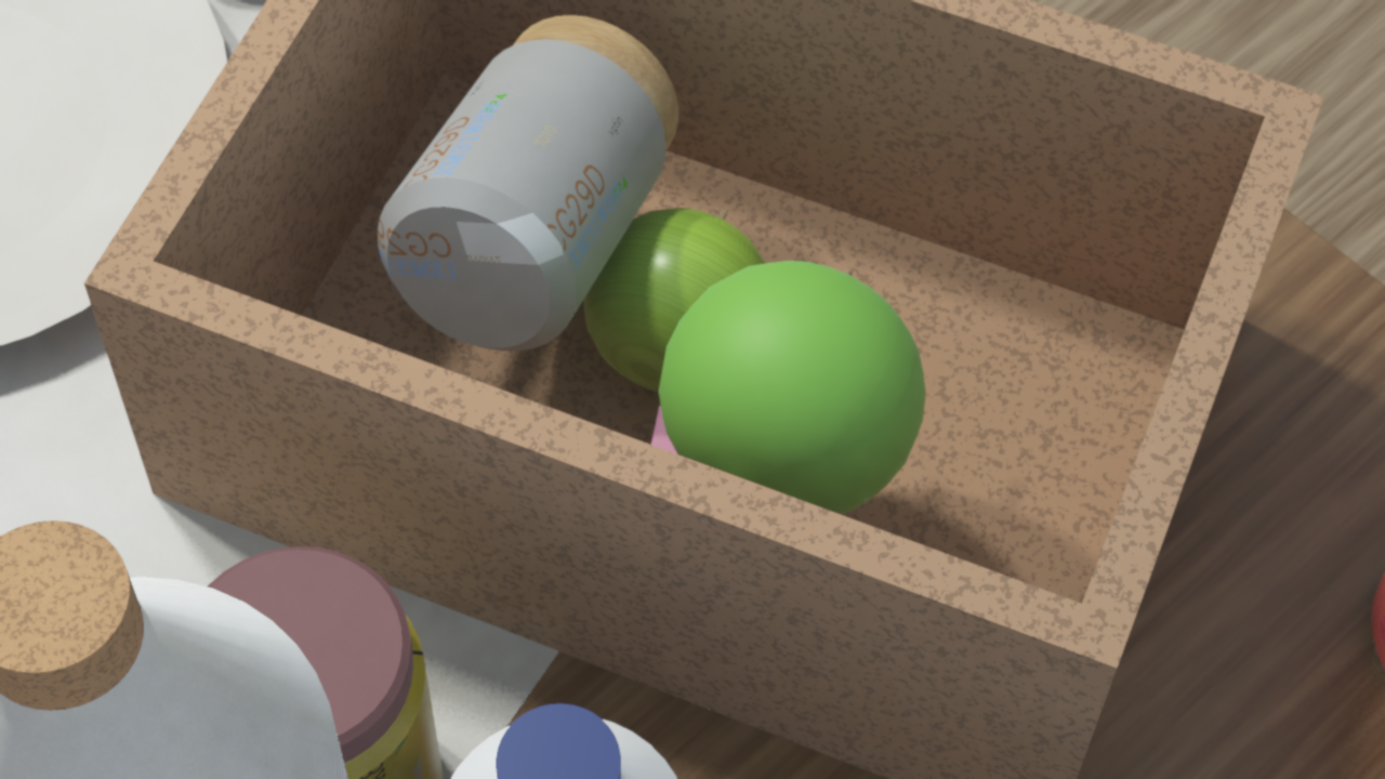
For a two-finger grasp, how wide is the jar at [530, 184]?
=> Roughly 6 centimeters
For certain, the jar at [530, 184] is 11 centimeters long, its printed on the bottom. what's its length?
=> 11 centimeters
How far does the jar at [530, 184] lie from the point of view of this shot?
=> Roughly 74 centimeters
